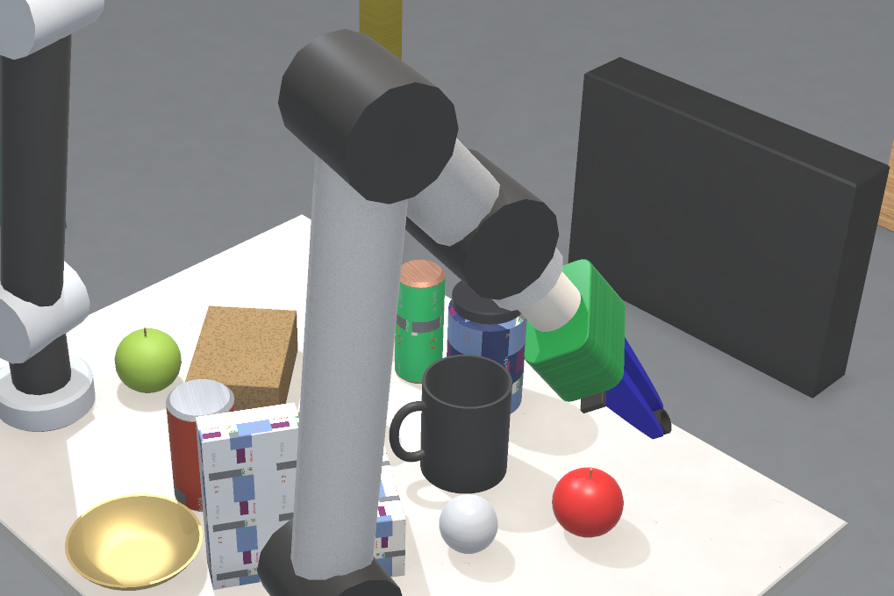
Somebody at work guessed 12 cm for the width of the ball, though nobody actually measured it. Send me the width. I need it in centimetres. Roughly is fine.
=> 6 cm
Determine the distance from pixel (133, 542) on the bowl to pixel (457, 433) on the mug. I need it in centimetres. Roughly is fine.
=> 33 cm
